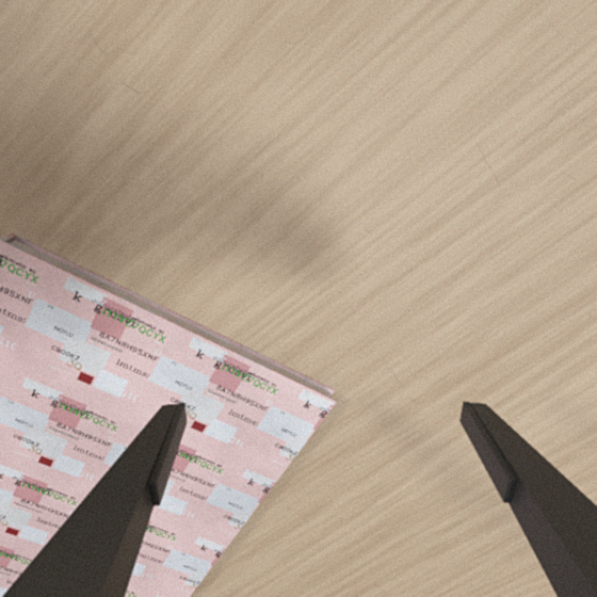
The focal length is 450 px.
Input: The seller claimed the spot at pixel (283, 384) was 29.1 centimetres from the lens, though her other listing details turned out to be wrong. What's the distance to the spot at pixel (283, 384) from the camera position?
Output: 21.6 centimetres.
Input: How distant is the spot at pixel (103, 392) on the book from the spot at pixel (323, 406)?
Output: 10.7 centimetres.
